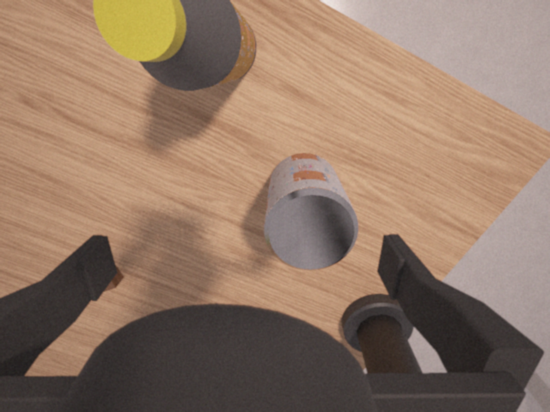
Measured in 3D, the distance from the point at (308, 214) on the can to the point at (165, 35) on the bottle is 15.1cm.
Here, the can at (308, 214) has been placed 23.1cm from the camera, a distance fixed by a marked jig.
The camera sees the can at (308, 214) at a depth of 23.1cm.
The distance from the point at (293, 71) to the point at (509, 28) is 109.7cm.
